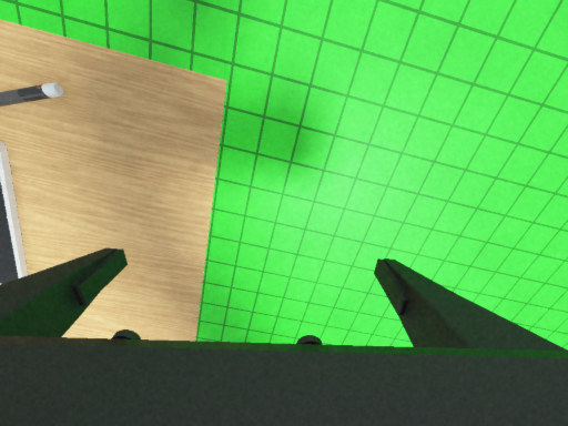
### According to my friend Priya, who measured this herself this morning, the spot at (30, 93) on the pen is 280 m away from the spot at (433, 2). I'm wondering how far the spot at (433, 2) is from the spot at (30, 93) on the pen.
About 275 mm, going by the photo. Is 280 m a typo?

